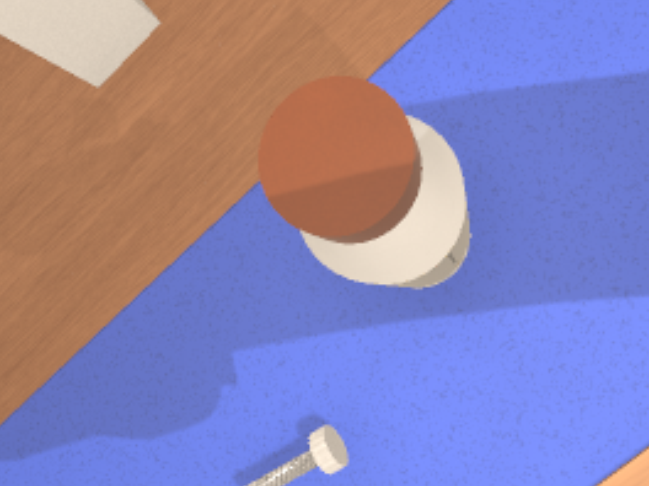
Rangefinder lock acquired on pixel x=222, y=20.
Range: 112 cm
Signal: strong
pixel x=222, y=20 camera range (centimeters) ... 112
